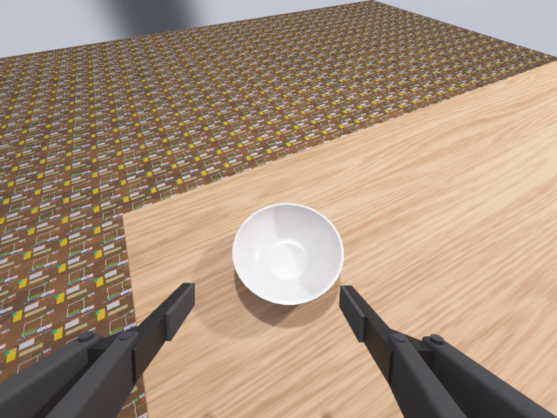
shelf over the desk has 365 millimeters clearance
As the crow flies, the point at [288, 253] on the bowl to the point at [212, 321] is 137 millimeters.
